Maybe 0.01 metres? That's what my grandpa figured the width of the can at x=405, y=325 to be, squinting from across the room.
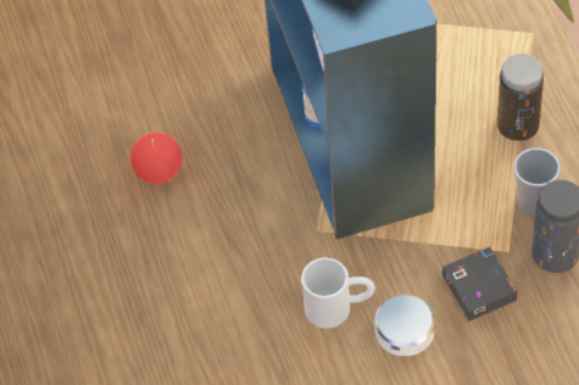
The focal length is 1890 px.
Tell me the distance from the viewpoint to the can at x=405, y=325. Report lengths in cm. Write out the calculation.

Actual span ≈ 8.4 cm
Opposite edges: (374, 325), (434, 325)
Apparent span = 434 - 374 = 60 px
Distance = focal length · actual span / apparent span = 1890 · 8.4 / 60 = 264.6 cm
